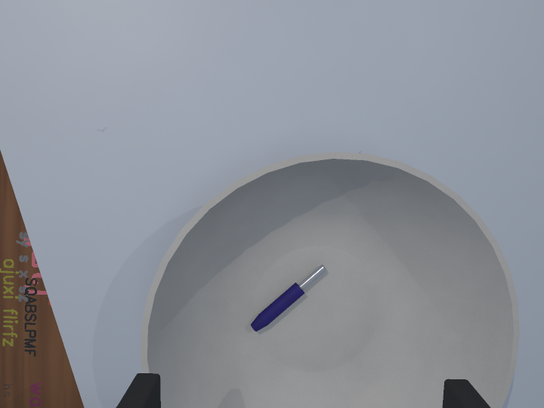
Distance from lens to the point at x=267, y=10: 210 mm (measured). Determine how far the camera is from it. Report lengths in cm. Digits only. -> 21
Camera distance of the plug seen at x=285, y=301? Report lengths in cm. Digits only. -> 21.3
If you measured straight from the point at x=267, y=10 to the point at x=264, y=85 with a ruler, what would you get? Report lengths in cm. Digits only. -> 3.6
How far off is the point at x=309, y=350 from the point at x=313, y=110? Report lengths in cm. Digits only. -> 12.5
